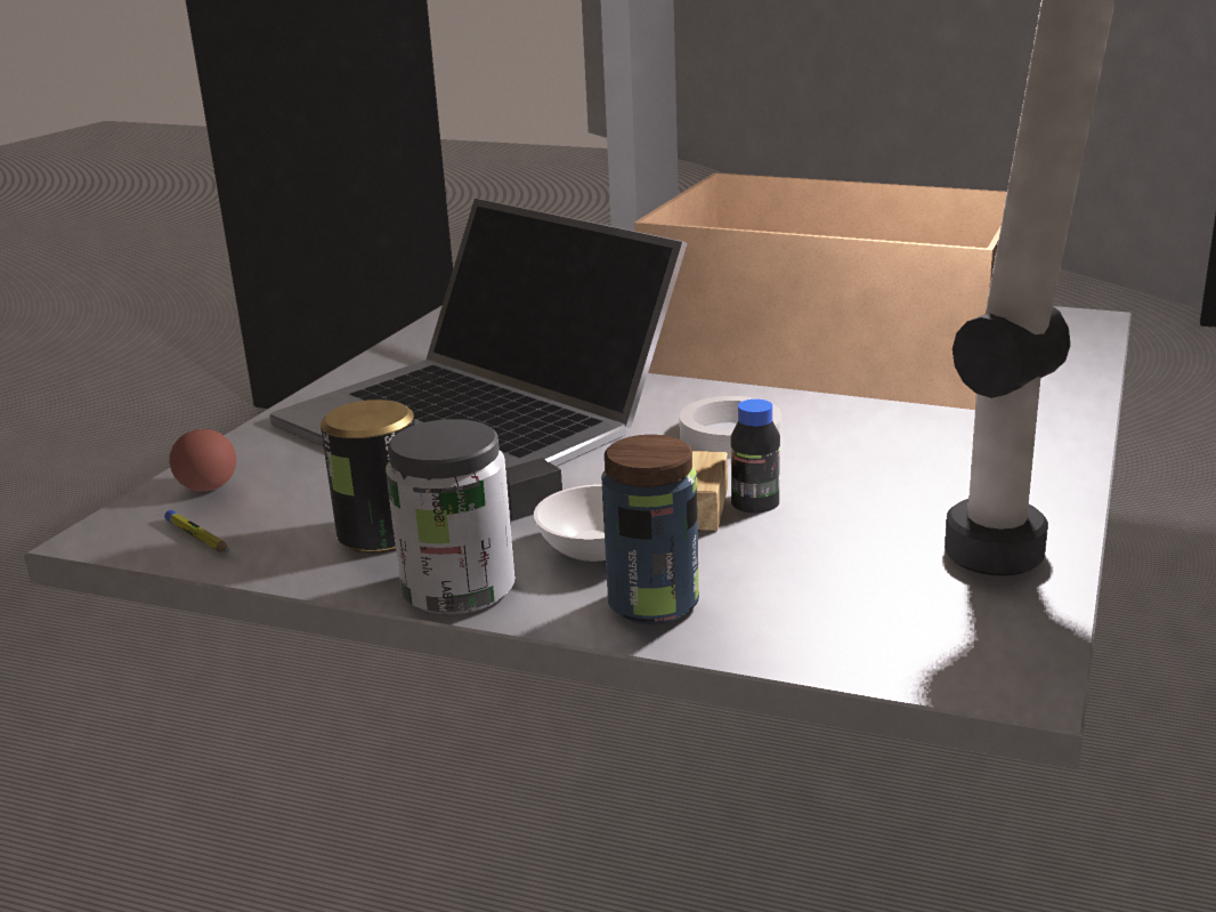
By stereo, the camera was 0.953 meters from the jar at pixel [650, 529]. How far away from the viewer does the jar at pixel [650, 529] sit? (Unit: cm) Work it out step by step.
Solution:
Depth = 95.3 cm, as given
No estimate is needed, so the answer is 95.3 cm.
